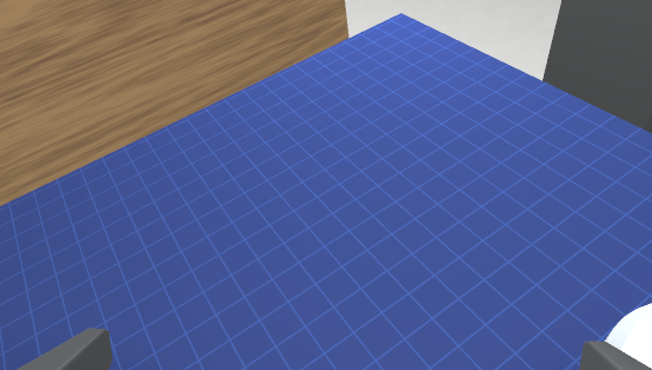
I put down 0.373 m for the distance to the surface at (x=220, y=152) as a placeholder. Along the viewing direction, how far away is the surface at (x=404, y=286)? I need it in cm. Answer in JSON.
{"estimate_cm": 27}

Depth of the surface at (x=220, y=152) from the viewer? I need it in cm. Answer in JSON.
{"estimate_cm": 37.8}

